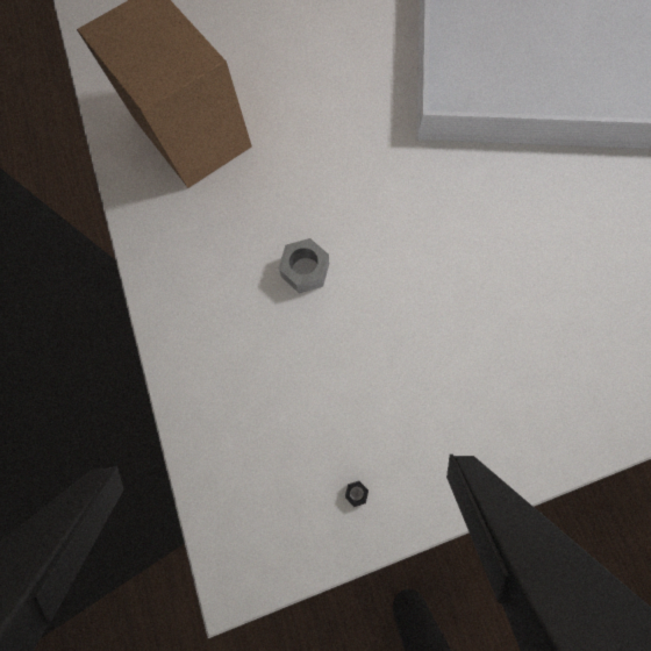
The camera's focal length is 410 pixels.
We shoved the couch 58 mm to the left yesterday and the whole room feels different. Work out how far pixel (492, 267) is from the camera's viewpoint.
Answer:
360 mm
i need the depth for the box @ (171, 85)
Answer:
306 mm
